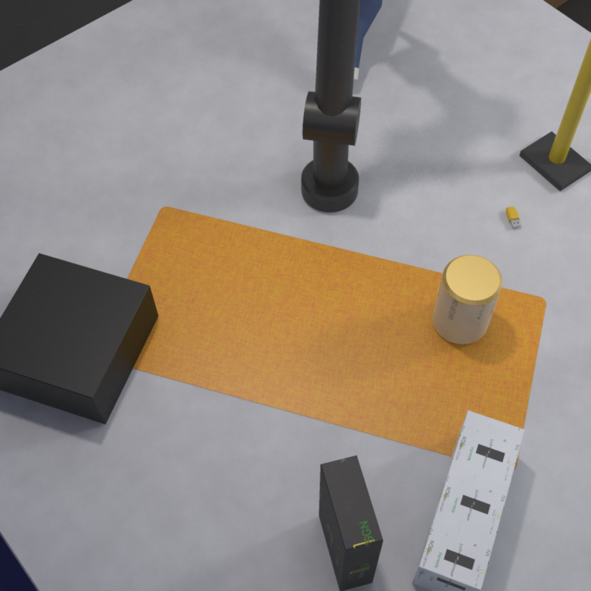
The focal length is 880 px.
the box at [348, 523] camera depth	34.1 in.
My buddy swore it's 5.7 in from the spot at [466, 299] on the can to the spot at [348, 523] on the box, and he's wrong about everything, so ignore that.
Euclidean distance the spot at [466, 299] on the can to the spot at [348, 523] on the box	13.3 in.
